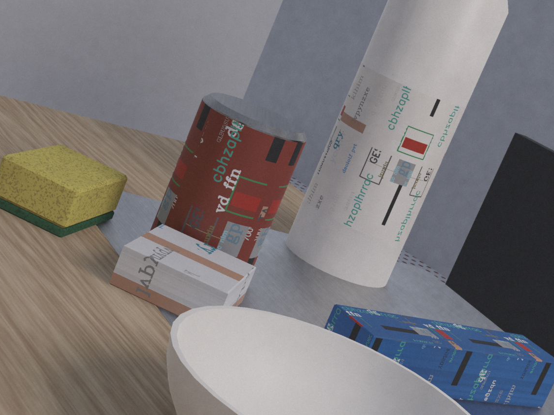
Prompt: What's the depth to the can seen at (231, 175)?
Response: 747 millimeters

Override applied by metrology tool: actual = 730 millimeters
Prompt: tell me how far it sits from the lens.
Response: 730 millimeters

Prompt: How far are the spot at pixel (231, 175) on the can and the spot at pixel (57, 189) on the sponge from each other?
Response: 107 millimeters

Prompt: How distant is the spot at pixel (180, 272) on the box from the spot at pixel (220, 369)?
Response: 119 millimeters

